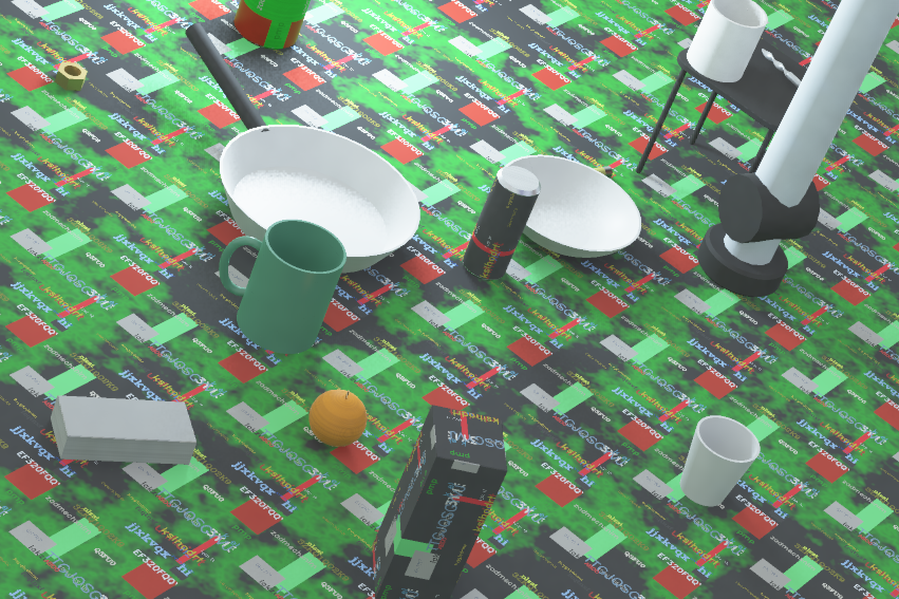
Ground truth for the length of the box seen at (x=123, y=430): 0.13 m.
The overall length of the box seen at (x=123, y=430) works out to 0.13 m.
